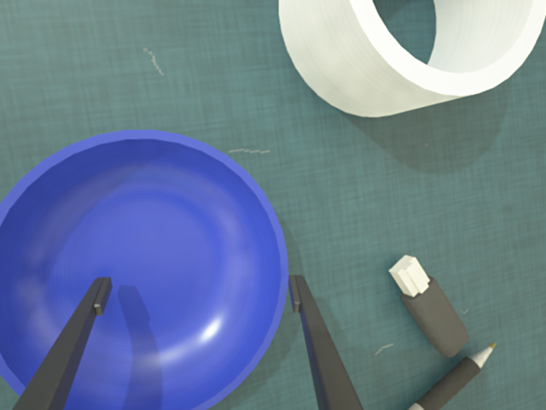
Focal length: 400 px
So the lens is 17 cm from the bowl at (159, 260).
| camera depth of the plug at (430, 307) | 21.7 cm |
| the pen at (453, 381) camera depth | 23.2 cm |
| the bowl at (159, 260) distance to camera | 17 cm |
